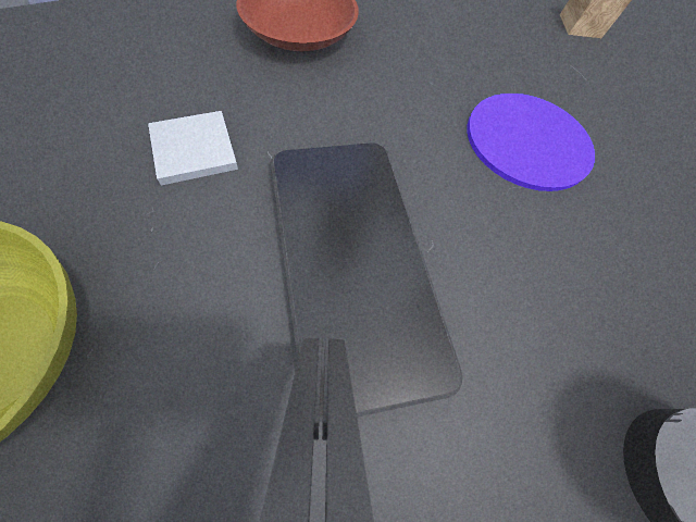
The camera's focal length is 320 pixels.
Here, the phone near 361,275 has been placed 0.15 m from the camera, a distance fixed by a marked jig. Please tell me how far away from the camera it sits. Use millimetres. 150
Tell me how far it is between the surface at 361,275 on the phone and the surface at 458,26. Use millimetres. 238
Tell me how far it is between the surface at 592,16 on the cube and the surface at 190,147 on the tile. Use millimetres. 318
